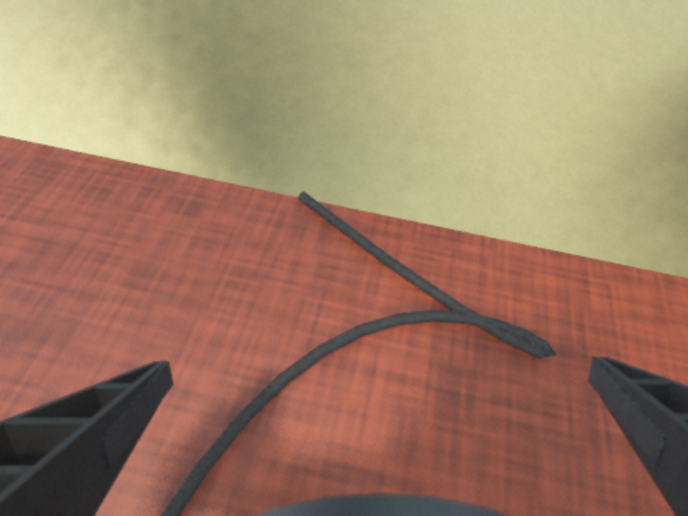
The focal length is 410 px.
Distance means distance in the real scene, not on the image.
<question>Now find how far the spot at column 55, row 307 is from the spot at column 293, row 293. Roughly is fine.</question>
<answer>10 cm</answer>
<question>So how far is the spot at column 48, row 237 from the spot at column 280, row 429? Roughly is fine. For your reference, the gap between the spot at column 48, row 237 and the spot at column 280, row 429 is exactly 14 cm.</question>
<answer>14 cm</answer>
